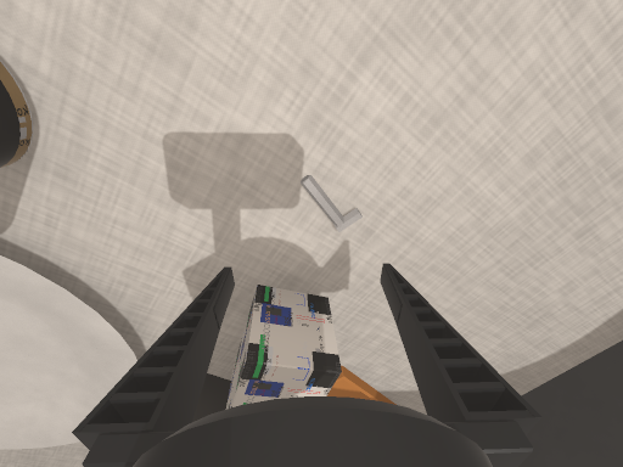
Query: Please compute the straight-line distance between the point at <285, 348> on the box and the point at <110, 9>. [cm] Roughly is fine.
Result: About 18 centimeters, straight-line.
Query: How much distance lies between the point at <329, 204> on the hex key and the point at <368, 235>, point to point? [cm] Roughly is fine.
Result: It comes to 4 centimeters.
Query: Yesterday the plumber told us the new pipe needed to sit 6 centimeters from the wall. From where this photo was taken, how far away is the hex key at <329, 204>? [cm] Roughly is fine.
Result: Roughly 15 centimeters from the viewpoint.
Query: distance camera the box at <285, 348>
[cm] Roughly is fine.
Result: Maybe 15 centimeters.
